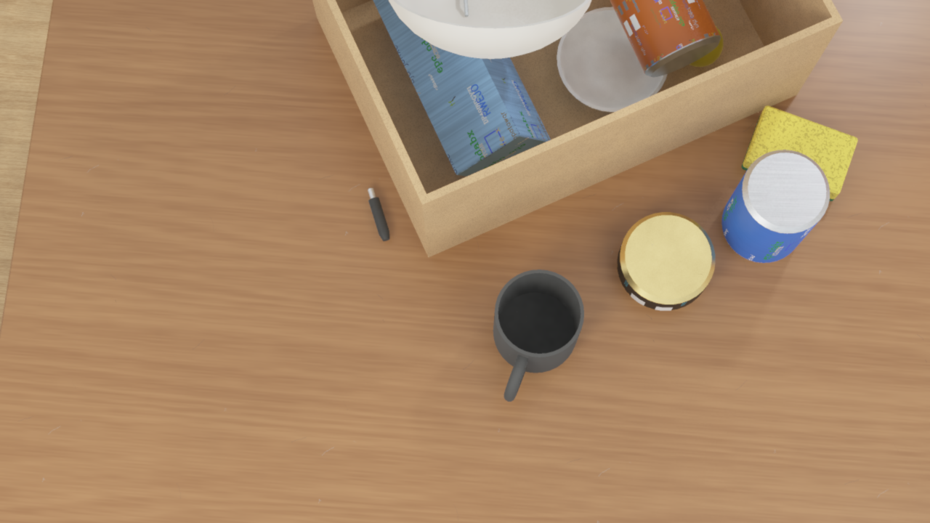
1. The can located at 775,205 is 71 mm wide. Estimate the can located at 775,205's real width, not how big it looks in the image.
71 mm
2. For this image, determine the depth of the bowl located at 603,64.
Roughly 1341 mm
